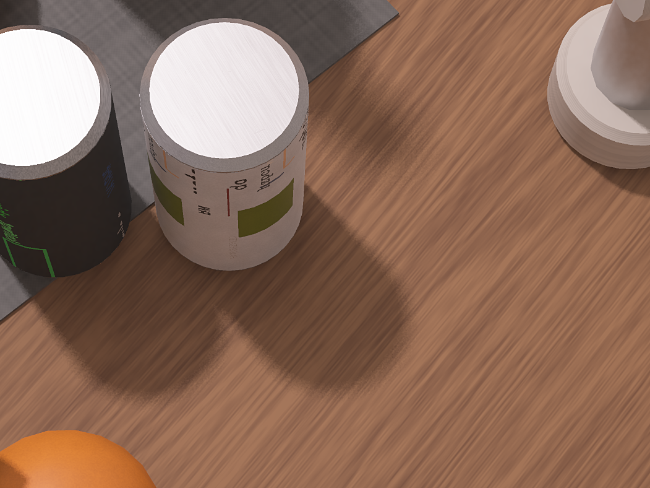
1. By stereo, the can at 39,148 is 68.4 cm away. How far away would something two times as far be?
136.8 cm
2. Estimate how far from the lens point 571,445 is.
77.8 cm
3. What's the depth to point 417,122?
82.9 cm
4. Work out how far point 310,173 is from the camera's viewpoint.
81.9 cm
